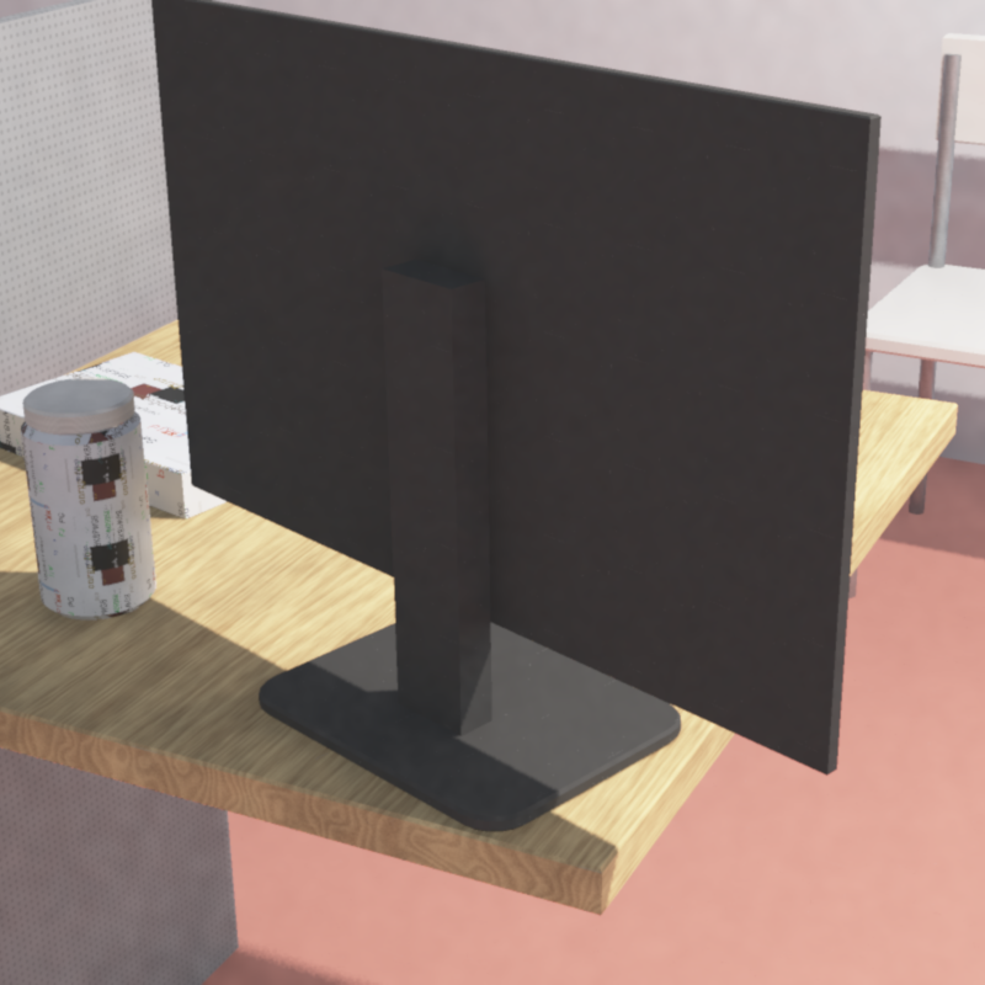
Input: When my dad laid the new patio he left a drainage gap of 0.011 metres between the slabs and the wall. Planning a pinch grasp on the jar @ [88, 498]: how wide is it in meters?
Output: 0.075
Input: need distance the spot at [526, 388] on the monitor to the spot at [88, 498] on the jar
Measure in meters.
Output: 0.355
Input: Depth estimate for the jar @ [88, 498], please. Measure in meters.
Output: 1.227
